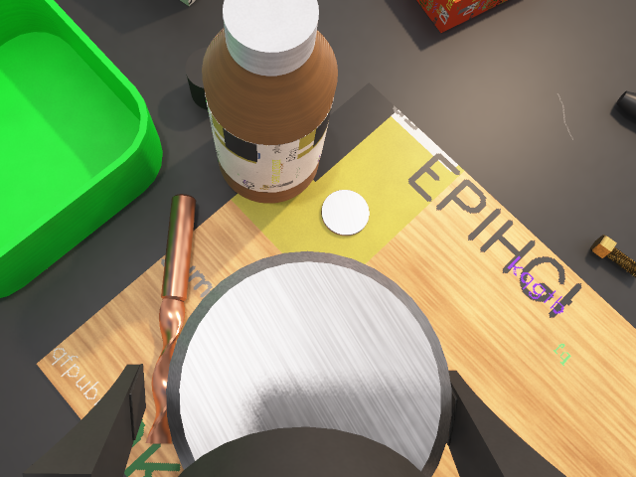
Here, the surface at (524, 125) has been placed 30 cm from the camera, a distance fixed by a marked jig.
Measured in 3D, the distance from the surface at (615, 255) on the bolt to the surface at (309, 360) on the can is 19.5 cm.
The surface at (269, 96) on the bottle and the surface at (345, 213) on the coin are 9.4 cm apart.
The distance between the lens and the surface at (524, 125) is 30 cm.
